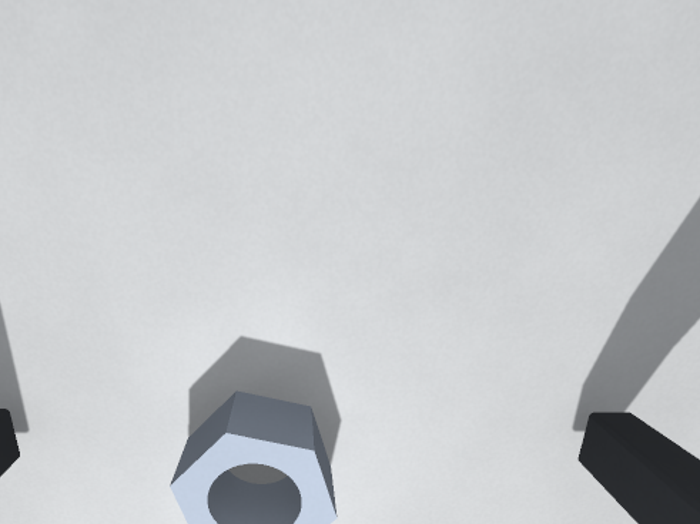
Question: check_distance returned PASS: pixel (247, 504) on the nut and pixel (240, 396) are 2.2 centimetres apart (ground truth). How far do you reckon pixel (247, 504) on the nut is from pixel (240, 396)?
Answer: 2.2 centimetres.

